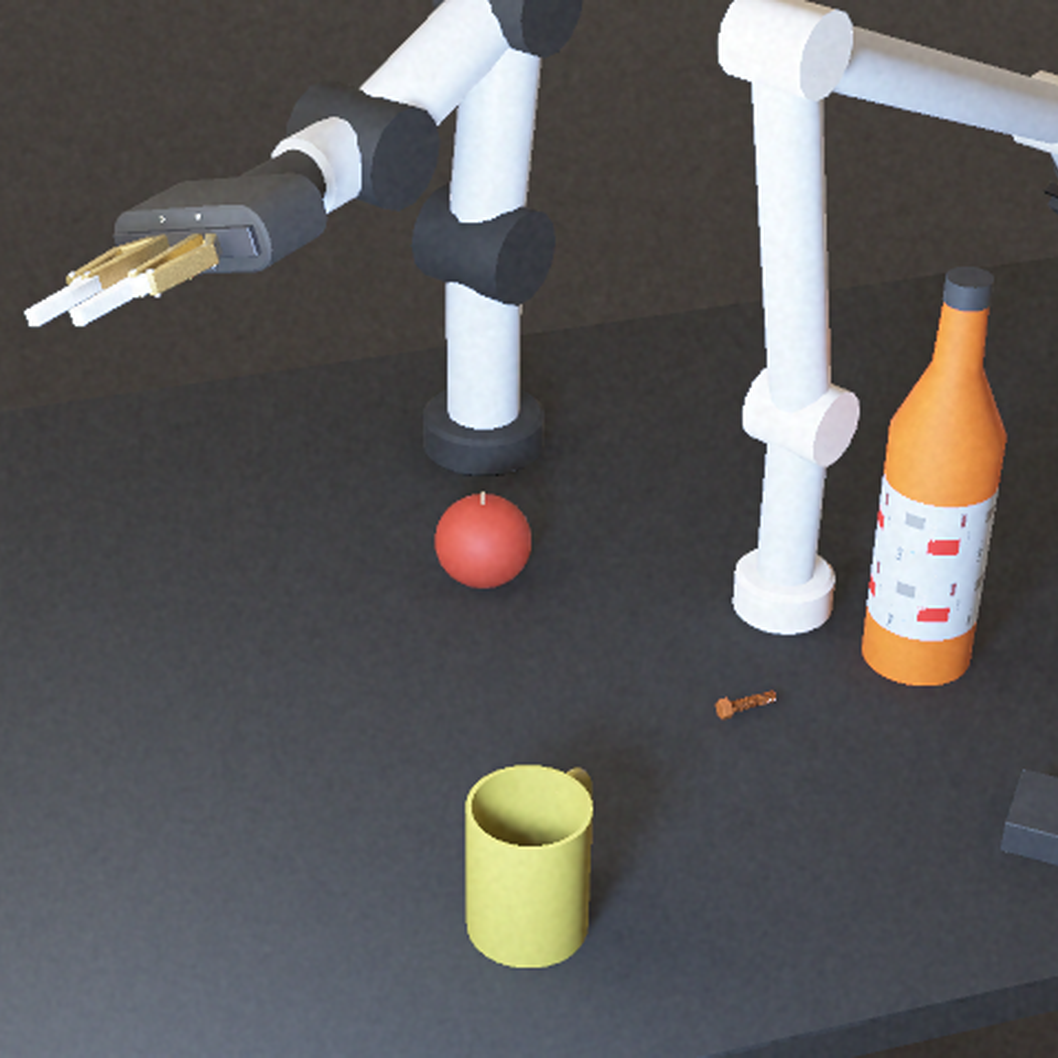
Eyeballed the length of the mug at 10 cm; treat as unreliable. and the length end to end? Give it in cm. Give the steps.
Distance ≈ 126.7 cm
Edge pixels: (529, 765), (529, 966)
Size in the image = 966 - 765 = 201 px
Focal length ≈ 2110 px
Physical size = distance · size in the image / focal length = 126.7 · 201 / 2110 = 12.1 cm
